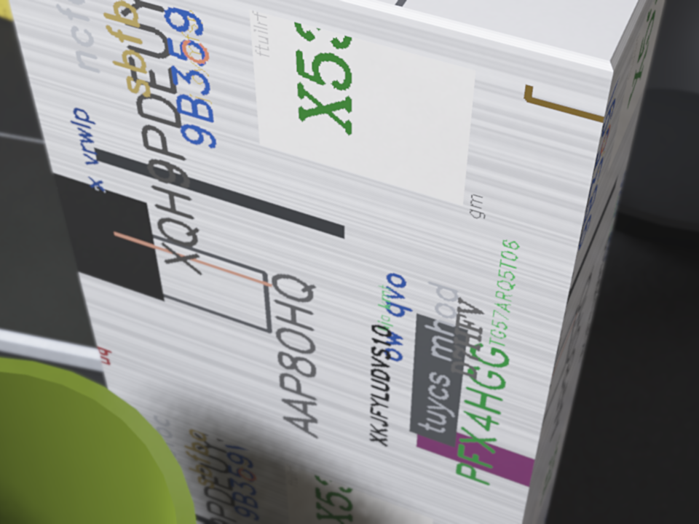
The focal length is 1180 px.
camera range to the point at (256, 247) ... 19 cm
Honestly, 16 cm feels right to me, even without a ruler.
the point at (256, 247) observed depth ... 19 cm
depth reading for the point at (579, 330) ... 21 cm
